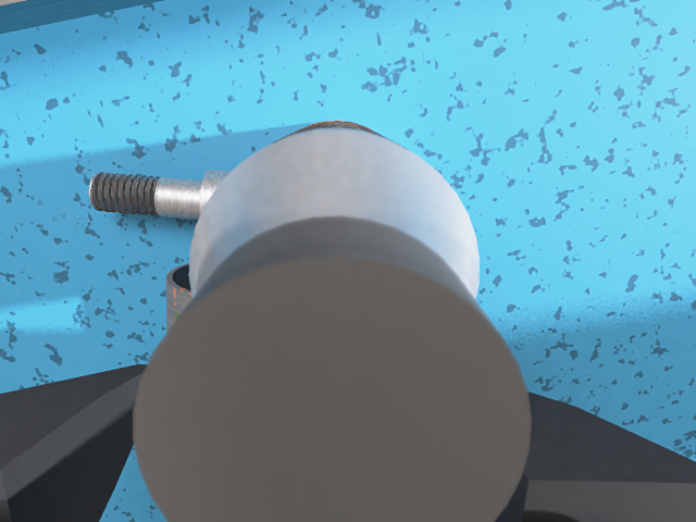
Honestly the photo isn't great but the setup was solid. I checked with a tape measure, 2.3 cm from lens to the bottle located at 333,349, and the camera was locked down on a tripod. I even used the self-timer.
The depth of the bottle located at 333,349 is 2.3 cm.
